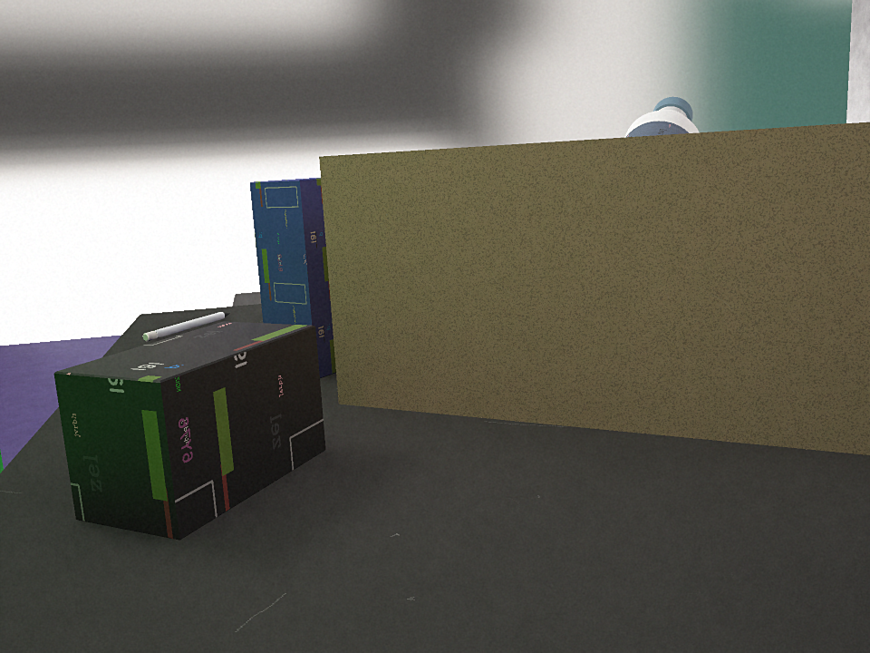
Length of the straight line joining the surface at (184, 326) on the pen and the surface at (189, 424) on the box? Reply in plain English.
The Euclidean distance from the surface at (184, 326) on the pen to the surface at (189, 424) on the box measures 519 millimeters.
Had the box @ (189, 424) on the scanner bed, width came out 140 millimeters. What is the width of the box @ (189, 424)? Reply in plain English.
In reality, the box @ (189, 424) is 140 millimeters wide.
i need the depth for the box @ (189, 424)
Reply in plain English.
Measured from the camera, the box @ (189, 424) is 379 millimeters away.
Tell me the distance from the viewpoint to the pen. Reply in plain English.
The z-distance from the camera to the pen is 886 millimeters.
